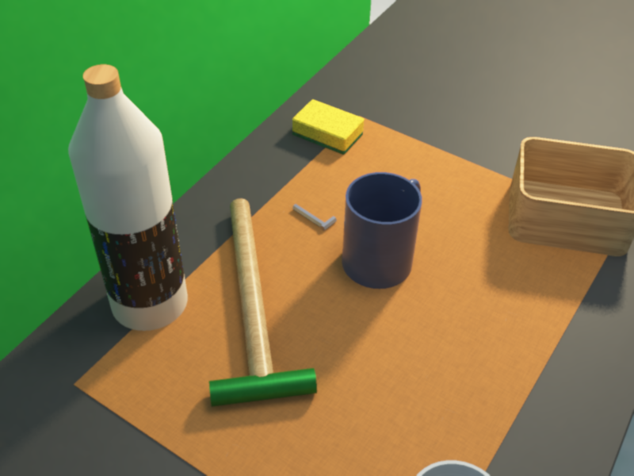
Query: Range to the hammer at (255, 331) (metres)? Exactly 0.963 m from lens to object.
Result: 0.963
